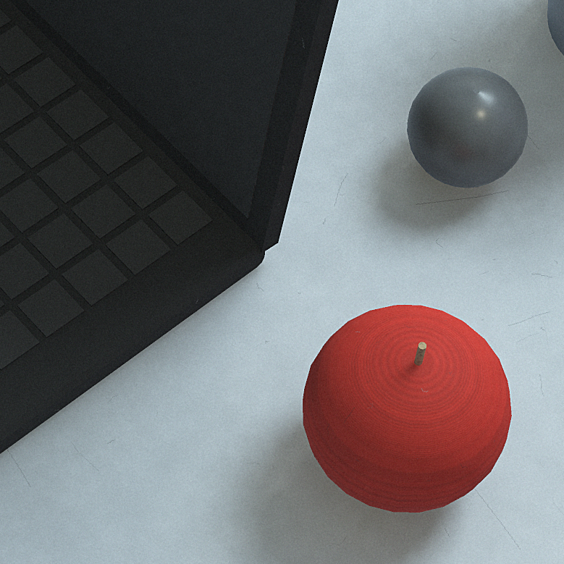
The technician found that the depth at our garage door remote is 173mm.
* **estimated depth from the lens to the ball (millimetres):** 643
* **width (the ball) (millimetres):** 42
